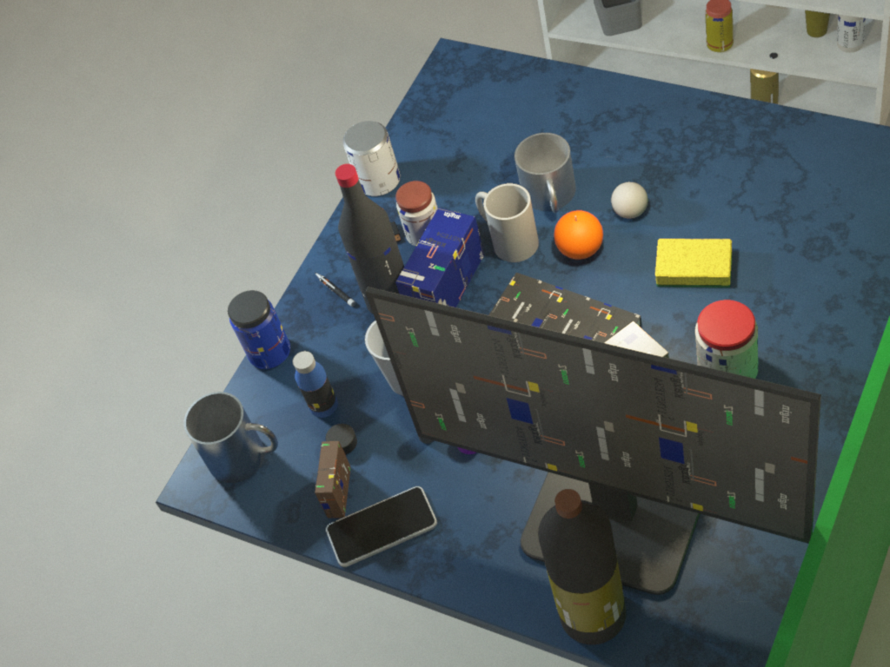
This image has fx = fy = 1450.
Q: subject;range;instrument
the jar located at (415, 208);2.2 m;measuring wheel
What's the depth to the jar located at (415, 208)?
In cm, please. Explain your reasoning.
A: Depth = 220.0 cm (as stated)
No estimate is needed, so the answer is 220.0 cm.
